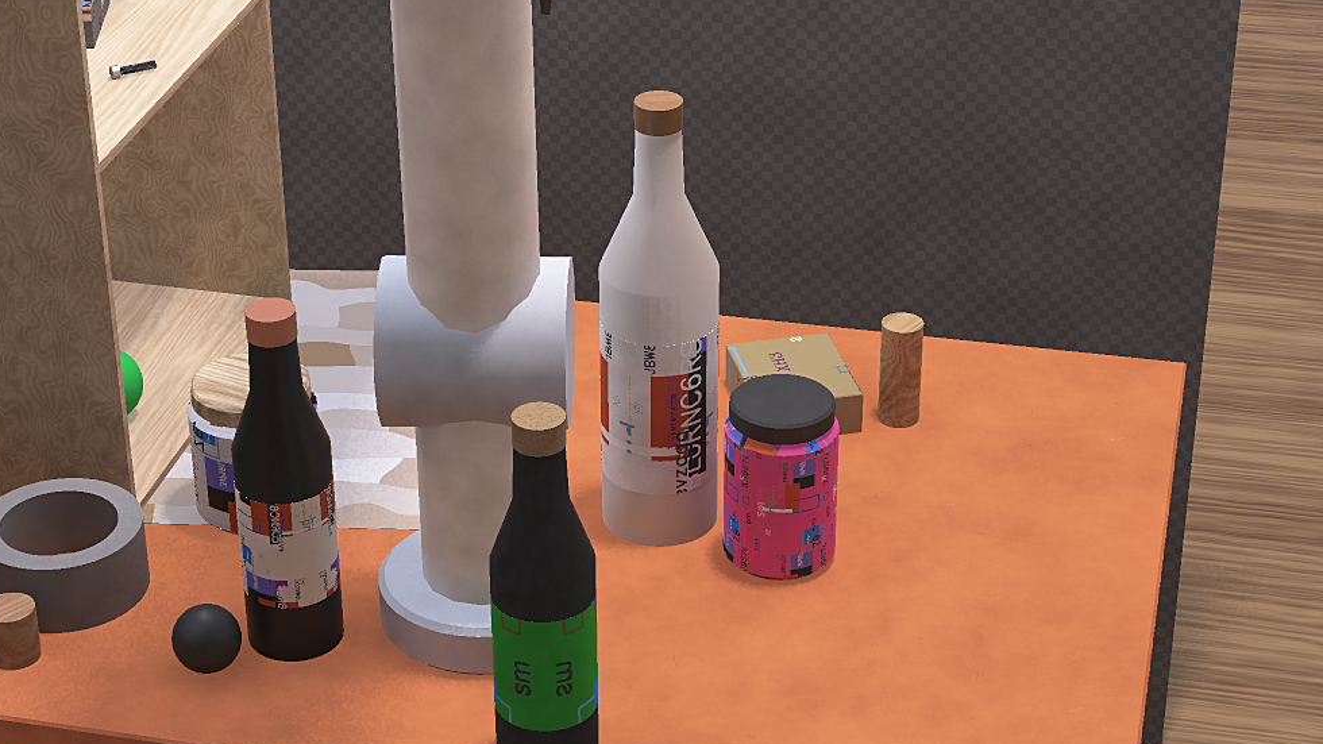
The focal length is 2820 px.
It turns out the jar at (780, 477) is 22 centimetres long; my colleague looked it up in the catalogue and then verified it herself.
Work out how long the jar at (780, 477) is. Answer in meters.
0.22
